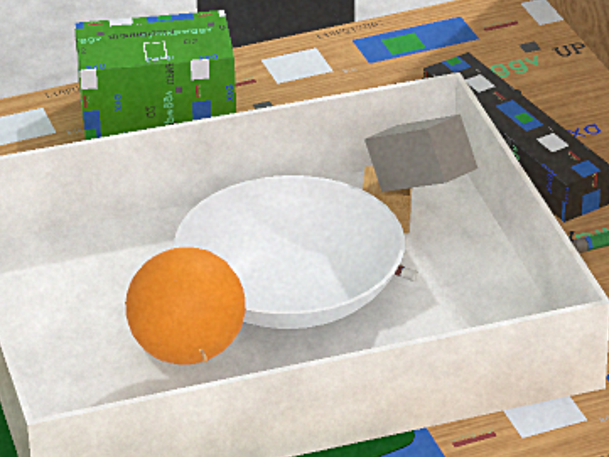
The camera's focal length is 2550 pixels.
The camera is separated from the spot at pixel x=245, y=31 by 10.5 ft.
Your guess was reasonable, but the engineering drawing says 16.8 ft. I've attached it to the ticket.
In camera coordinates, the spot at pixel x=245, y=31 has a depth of 16.8 ft.
